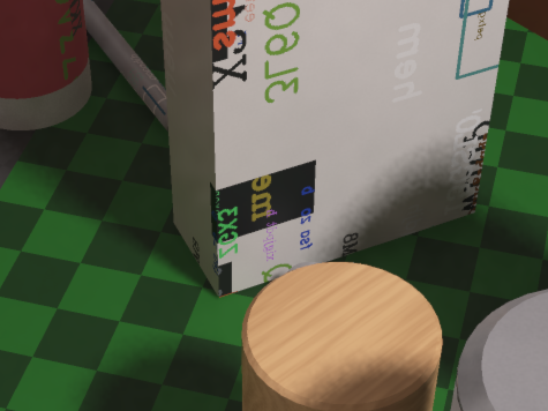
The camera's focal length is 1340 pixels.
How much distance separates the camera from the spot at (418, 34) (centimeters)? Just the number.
40.2
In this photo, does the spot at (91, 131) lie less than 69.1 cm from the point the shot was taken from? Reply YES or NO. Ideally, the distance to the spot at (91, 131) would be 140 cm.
YES
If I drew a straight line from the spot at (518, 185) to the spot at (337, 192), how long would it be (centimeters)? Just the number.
8.4
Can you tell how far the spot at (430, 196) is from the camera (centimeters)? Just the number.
45.4
